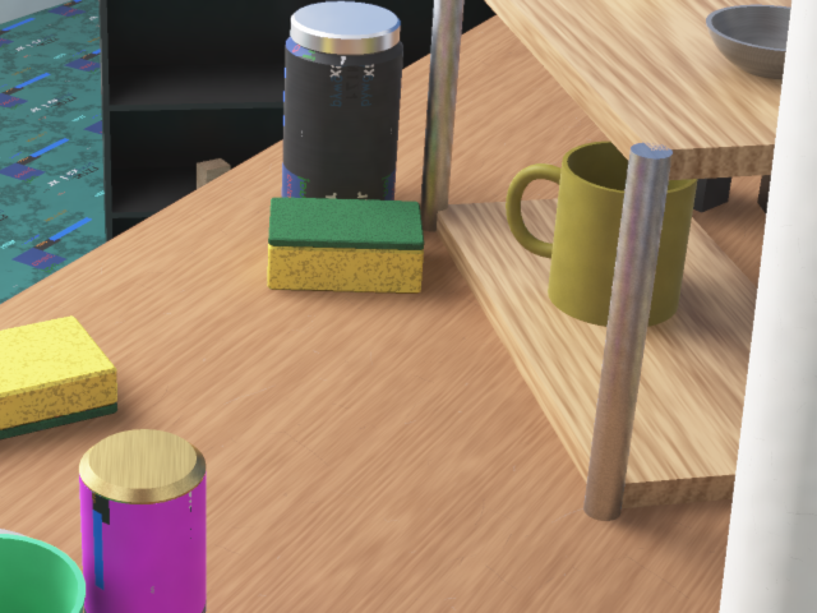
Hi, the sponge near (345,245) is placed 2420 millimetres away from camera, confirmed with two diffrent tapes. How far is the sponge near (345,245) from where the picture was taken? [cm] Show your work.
Depth ≈ 242.0 cm (given)
So the depth is 242.0 cm.
